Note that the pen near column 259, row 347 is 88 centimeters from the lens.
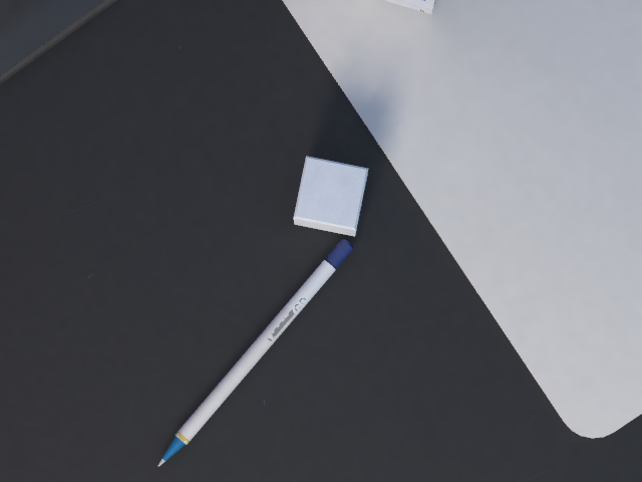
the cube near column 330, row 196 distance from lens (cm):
87
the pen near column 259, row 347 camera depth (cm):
88
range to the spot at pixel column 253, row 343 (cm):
88
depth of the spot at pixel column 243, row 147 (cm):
90
